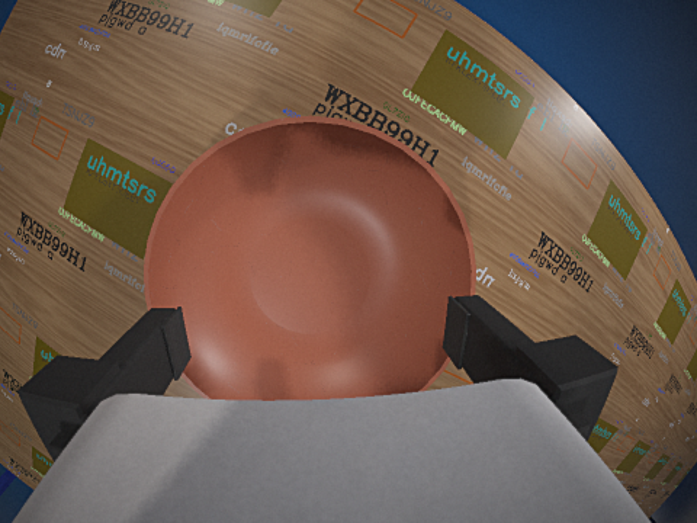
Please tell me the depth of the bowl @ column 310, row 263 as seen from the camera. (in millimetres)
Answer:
around 204 millimeters
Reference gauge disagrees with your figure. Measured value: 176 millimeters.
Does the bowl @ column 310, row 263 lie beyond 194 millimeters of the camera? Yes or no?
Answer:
no
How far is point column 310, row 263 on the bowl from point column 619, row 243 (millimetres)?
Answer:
around 229 millimeters
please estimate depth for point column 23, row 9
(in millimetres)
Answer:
around 111 millimeters
